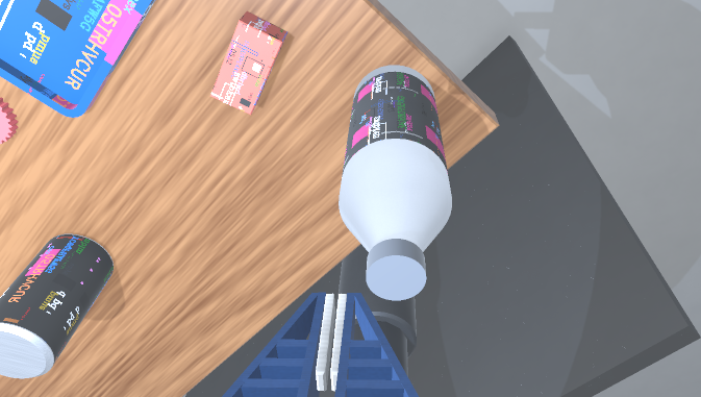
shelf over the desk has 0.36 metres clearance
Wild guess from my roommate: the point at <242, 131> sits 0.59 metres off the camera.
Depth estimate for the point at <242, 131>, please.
0.463 metres
